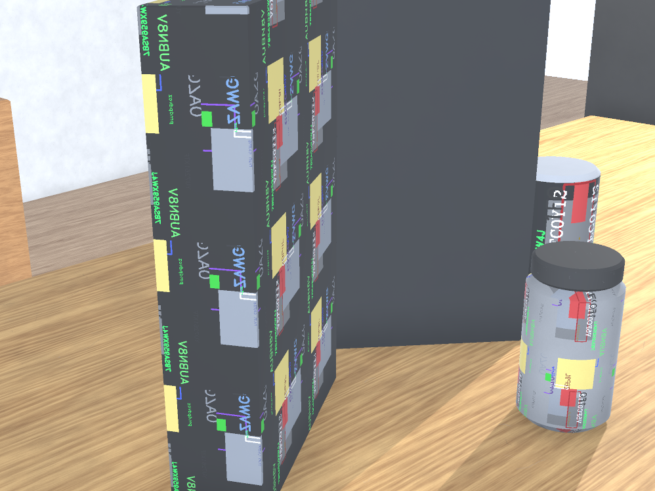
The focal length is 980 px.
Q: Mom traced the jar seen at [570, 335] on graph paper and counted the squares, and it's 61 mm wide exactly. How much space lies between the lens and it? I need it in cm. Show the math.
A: Physical size ≈ 6.1 cm (as stated)
Opposite edges: (522, 331), (619, 342)
Size in pixels = √((619 - 522)² + (342 - 331)²) = 98 px
Depth = focal length × physical size / size in pixels = 980 × 6.1 / 98 = 61.0 cm
